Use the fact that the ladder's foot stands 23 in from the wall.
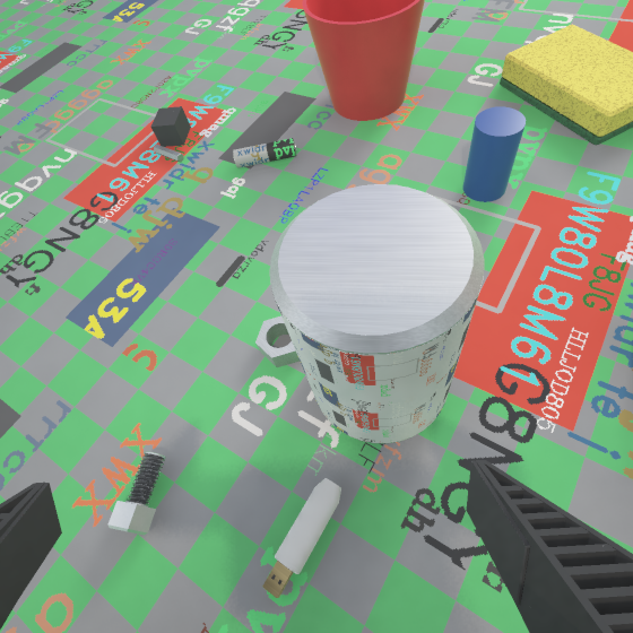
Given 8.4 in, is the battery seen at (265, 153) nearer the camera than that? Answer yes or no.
no

